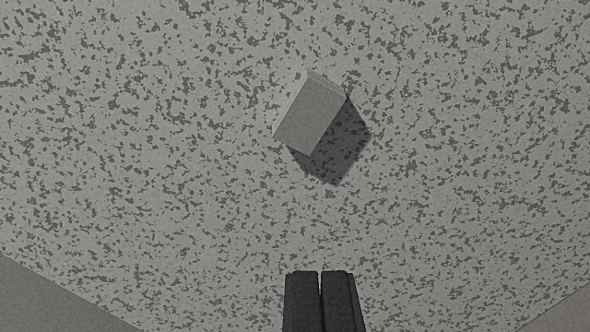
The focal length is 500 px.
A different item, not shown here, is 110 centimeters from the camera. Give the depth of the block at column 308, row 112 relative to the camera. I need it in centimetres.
approximately 25 centimeters
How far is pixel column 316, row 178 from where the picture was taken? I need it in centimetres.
approximately 28.7 centimeters
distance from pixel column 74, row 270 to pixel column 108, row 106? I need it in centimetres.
approximately 11.7 centimeters
